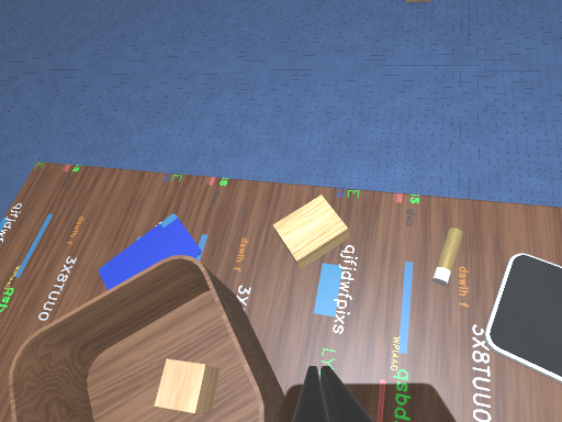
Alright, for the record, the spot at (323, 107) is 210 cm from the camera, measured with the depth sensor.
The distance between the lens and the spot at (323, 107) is 210 cm.
